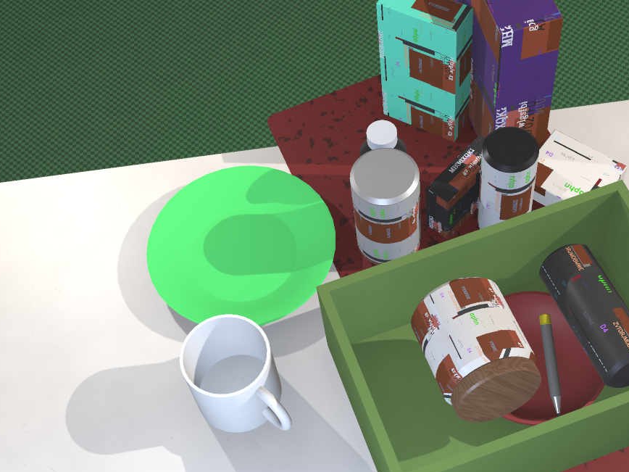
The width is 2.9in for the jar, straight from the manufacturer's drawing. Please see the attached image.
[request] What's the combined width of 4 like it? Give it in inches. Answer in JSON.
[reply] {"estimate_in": 11.6}
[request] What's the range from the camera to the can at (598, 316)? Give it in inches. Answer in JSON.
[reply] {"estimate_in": 33.4}
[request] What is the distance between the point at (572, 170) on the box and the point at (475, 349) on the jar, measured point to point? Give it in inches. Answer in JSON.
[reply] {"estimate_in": 10}
